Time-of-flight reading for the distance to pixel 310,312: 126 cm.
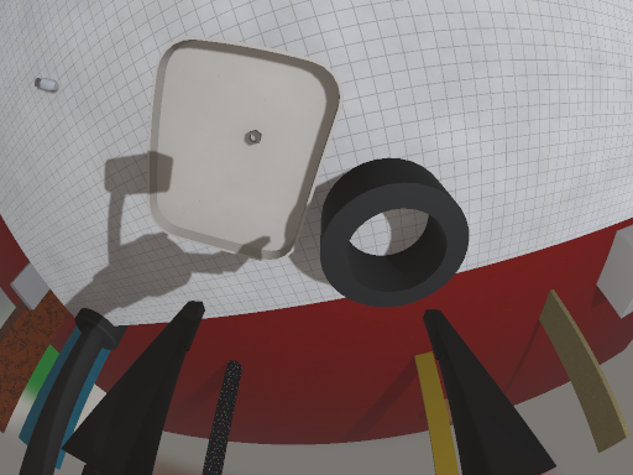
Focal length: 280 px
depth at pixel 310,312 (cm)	126
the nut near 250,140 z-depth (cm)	14
